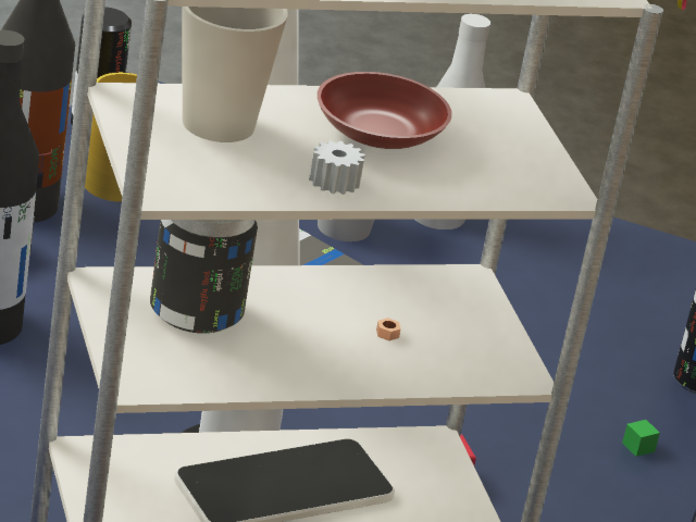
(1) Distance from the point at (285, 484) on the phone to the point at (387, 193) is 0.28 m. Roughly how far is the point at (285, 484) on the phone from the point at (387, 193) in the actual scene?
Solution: 0.28 m
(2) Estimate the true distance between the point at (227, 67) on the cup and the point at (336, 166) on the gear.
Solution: 0.09 m
